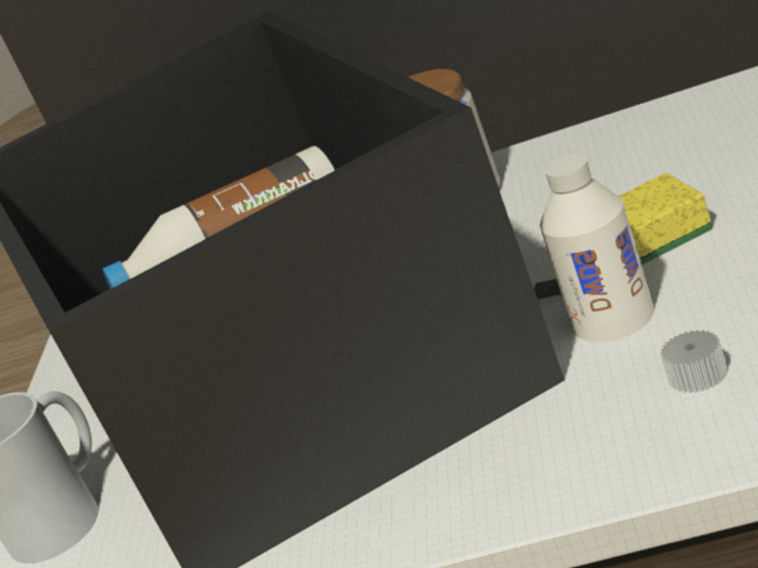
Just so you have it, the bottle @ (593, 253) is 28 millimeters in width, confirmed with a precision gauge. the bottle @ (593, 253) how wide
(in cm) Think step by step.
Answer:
Actual span = 2.8 cm (given)
So the width is 2.8 cm.
